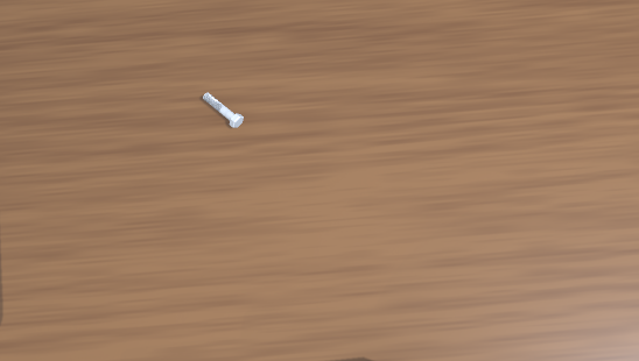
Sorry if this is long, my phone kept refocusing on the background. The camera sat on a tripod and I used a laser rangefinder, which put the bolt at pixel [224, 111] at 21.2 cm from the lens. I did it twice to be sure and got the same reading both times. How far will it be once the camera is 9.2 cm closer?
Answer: That would be 12 cm.
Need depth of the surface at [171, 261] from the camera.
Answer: It's 19.8 cm away.
